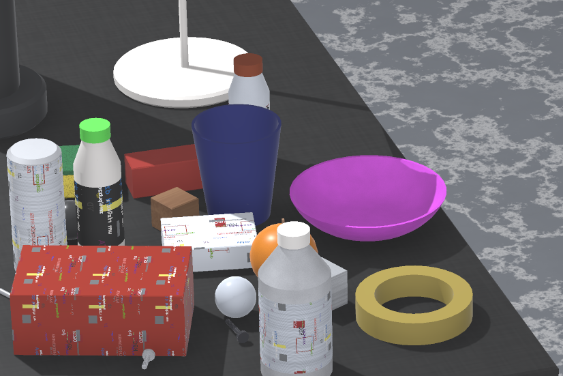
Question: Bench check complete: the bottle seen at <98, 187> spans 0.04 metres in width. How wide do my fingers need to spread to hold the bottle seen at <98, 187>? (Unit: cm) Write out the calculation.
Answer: Real size = 4.0 cm, as given
No estimate is needed, so the answer is 4.0 cm.
